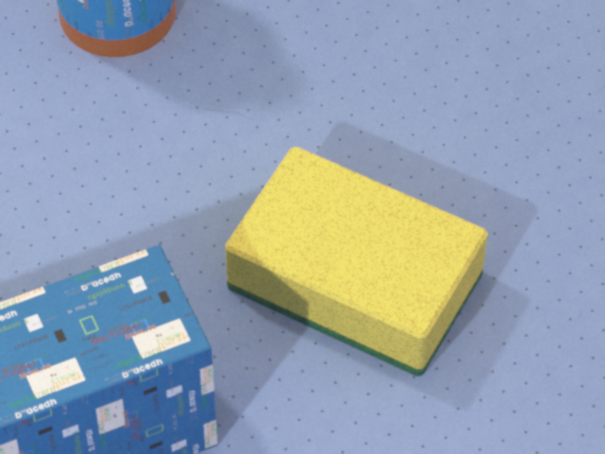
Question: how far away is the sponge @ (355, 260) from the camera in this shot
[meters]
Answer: 1.125

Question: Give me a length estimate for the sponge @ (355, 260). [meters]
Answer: 0.117

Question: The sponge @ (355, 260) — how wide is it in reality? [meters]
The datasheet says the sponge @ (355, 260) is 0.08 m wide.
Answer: 0.08

